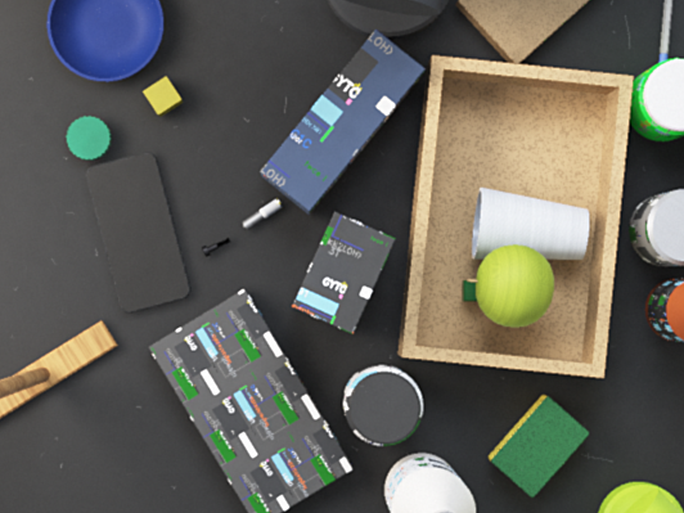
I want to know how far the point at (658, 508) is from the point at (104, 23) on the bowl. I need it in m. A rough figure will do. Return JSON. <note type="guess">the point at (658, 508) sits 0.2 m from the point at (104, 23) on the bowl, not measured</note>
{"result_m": 0.7}

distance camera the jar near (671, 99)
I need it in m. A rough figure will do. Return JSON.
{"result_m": 1.8}

